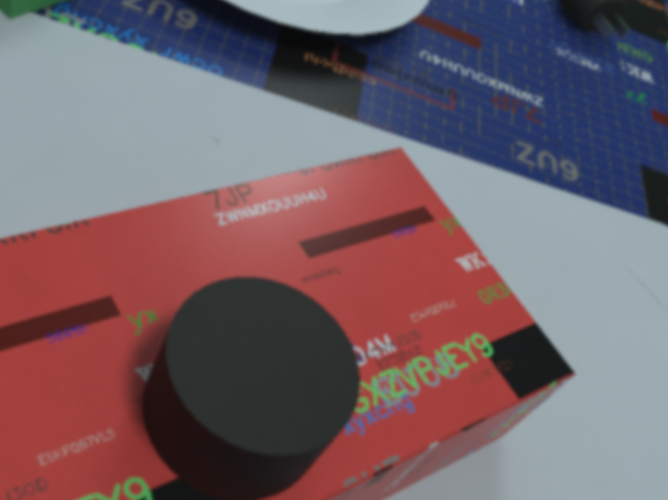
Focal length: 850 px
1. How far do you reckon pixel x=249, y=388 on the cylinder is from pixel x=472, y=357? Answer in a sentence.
The 3D distance between pixel x=249, y=388 on the cylinder and pixel x=472, y=357 comes to 3.5 inches.
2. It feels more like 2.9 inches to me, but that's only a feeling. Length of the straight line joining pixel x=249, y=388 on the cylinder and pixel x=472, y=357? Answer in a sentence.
Measured in 3D, the distance from pixel x=249, y=388 on the cylinder to pixel x=472, y=357 is 3.5 inches.
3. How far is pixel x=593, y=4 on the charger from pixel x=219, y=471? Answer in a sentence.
Measured in 3D, the distance from pixel x=593, y=4 on the charger to pixel x=219, y=471 is 15.5 inches.
